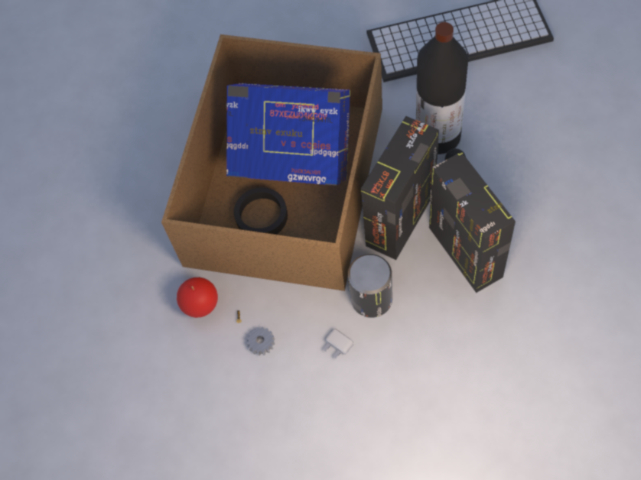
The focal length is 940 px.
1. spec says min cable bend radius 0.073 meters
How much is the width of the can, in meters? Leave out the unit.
0.07
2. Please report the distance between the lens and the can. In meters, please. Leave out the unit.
1.56
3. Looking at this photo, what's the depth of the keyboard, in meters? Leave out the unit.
1.92
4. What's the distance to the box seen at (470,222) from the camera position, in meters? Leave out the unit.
1.51
